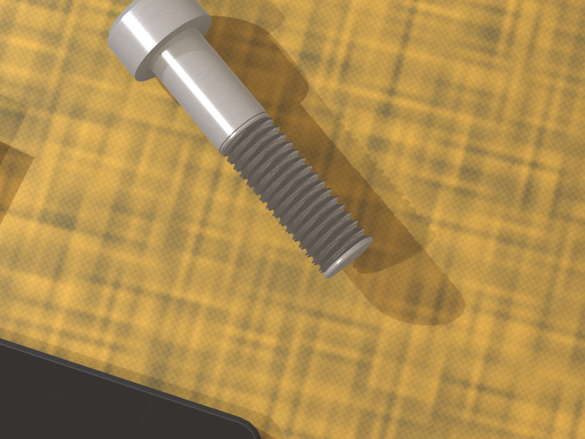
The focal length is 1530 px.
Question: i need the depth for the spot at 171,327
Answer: 0.484 m

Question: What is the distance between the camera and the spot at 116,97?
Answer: 0.499 m

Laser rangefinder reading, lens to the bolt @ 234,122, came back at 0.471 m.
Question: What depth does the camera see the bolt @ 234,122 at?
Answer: 0.471 m

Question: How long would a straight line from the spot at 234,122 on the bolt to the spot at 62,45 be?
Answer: 0.07 m

